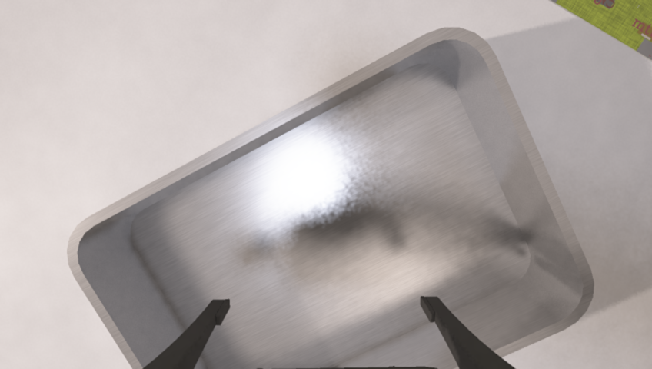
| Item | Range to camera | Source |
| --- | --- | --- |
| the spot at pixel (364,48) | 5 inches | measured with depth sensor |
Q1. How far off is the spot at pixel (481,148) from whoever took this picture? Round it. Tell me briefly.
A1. The distance from the camera to the spot at pixel (481,148) is 5 inches.

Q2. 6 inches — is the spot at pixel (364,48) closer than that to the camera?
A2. yes

